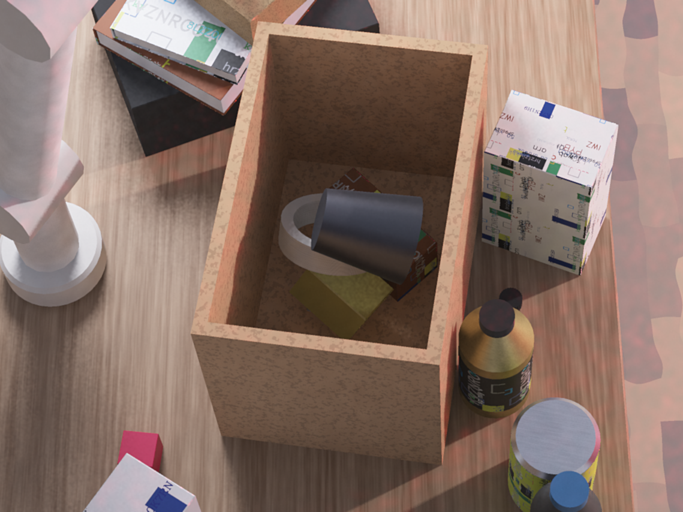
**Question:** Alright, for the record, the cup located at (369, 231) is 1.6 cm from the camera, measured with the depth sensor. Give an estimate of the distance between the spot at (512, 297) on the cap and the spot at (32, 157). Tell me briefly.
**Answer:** approx 0.47 m

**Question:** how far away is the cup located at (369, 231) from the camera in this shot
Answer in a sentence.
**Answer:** 1.6 cm can't be right. It looks like about 1.6 m.

